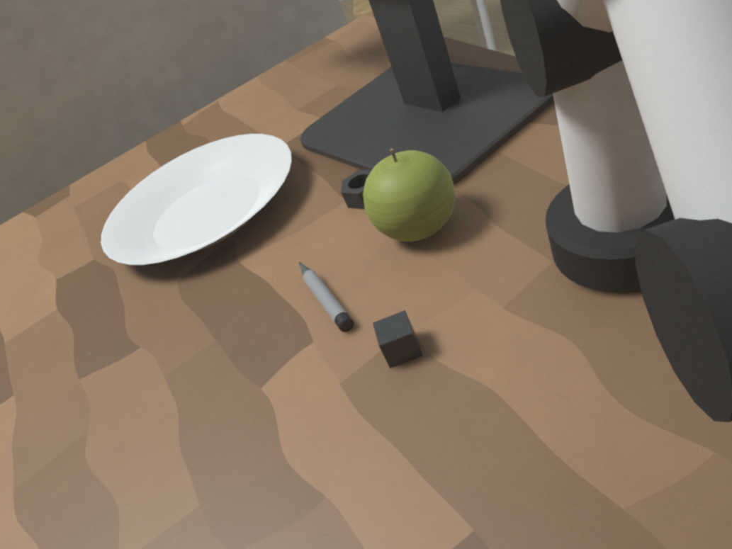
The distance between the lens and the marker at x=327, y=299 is 47.4 cm.
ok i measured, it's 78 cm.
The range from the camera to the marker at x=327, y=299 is 78 cm.
